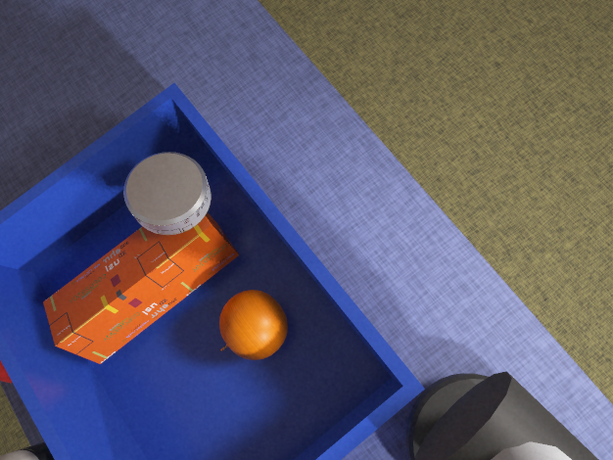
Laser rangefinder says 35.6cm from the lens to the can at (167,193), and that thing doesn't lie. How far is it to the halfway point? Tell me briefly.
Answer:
That comes to 17.8cm.
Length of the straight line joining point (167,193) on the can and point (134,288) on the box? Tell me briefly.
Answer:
I get 8.2cm.
